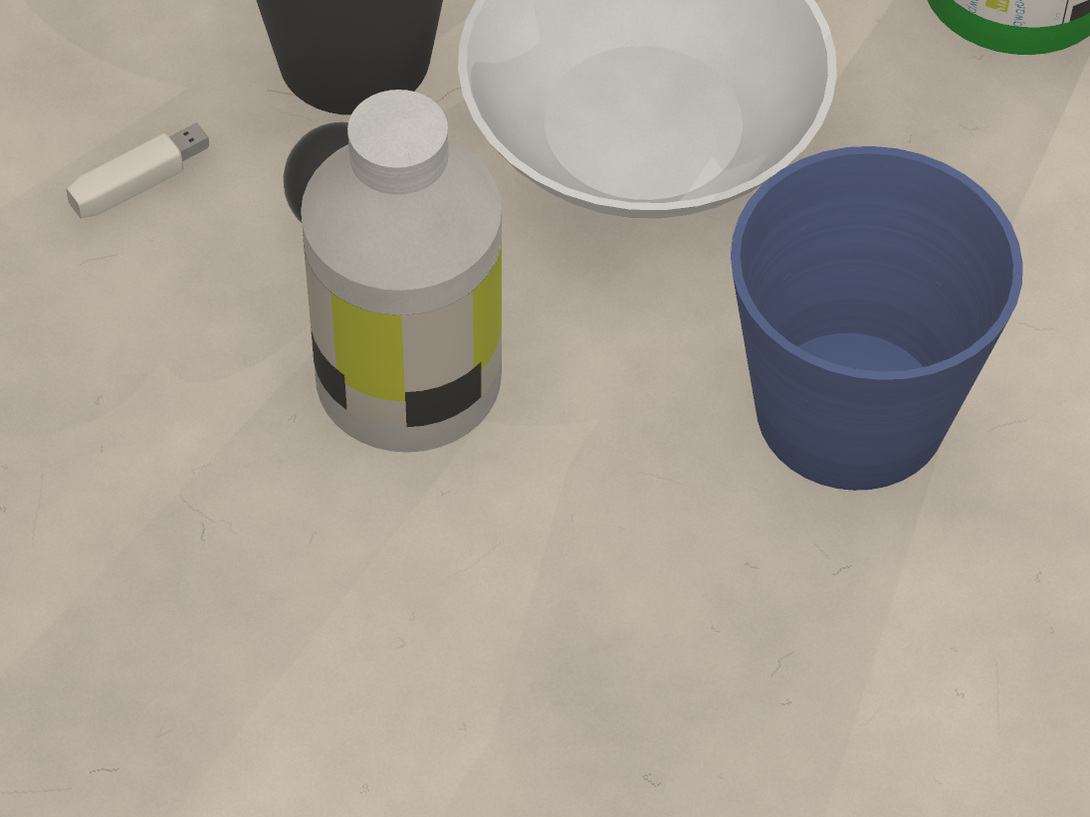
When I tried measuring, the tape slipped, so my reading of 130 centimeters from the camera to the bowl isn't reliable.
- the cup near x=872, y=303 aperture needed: 9 centimeters
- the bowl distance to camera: 110 centimeters
